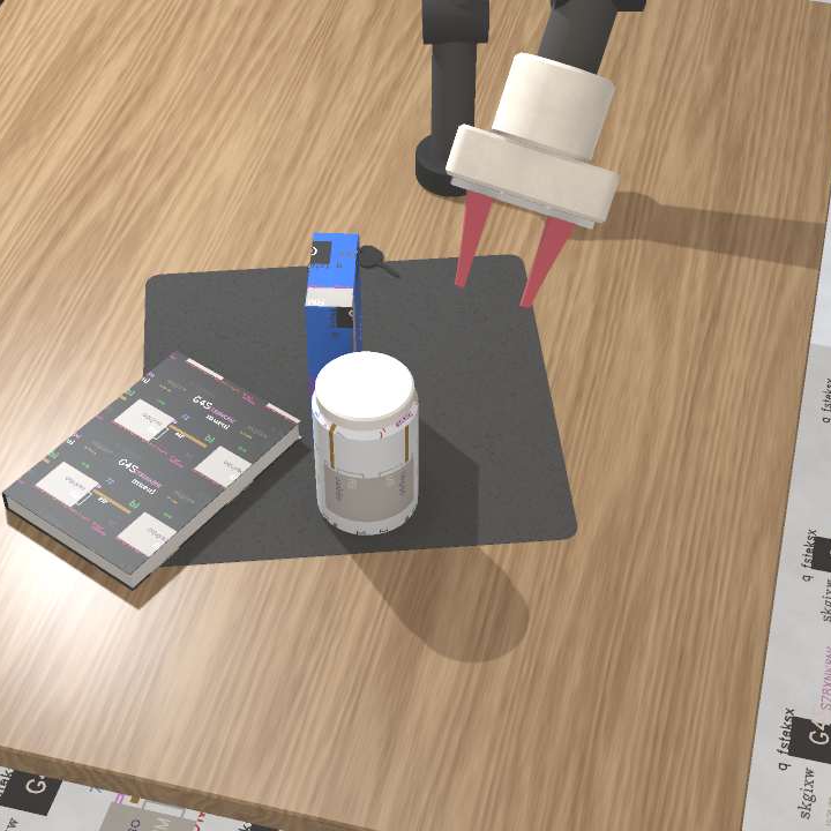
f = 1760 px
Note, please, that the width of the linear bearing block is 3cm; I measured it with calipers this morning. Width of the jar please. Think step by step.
Distance from the camera ~ 143.1 cm
Edges: (314, 443), (418, 443)
Apparent span = 418 - 314 = 104 px
Real span = distance from the camera * apparent span / focal length = 143.1 * 104 / 1760 = 8.5 cm
